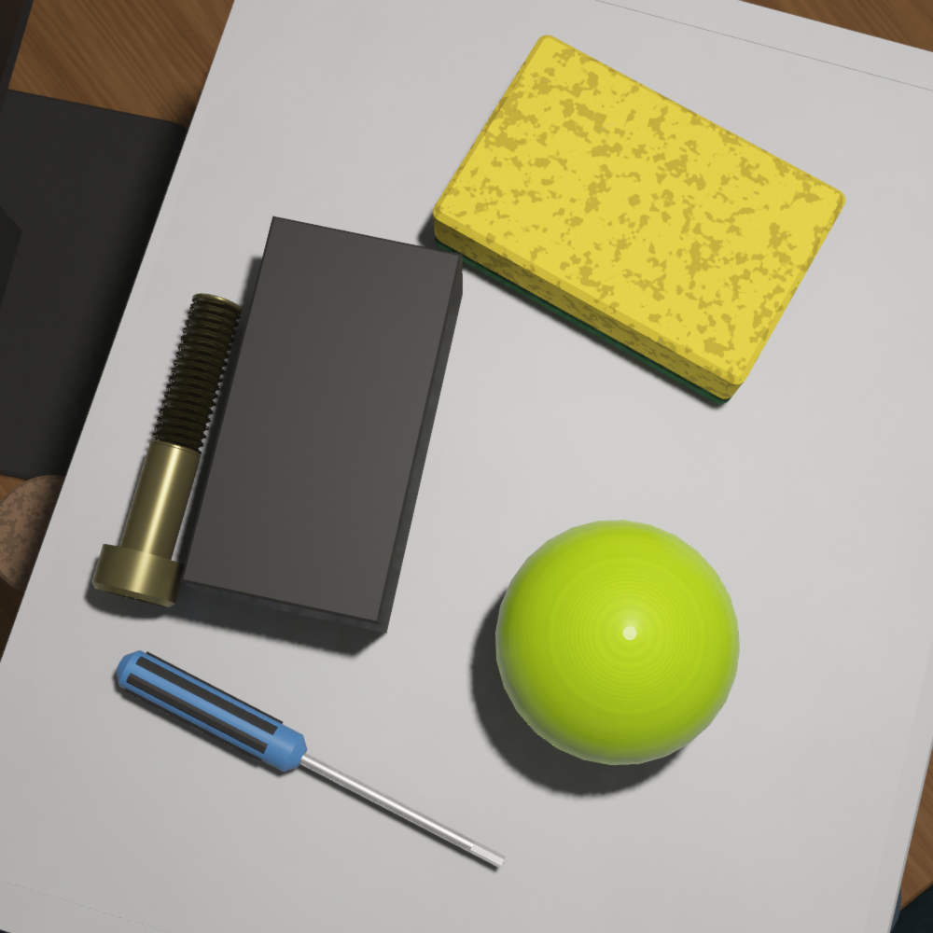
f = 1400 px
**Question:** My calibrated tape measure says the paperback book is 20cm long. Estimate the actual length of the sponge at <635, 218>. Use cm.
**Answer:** My estimate is 10cm.

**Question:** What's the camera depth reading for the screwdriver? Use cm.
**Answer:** About 40cm from the camera.

